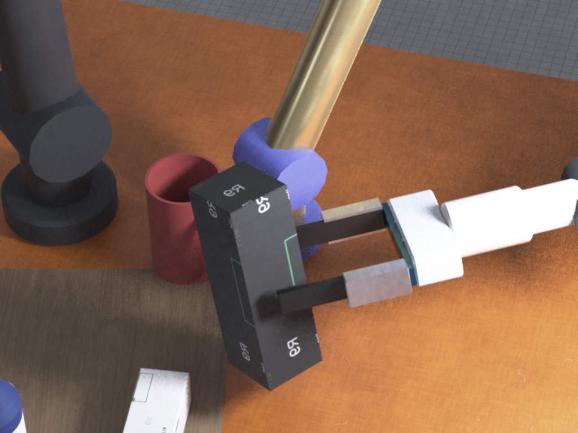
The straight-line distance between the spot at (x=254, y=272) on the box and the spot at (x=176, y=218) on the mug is 20 centimeters.
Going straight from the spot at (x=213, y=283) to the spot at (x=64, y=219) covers 27 centimeters.
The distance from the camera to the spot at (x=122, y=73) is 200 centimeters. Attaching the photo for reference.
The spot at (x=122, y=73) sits 200 centimeters from the camera.
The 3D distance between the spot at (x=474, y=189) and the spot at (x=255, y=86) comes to 28 centimeters.
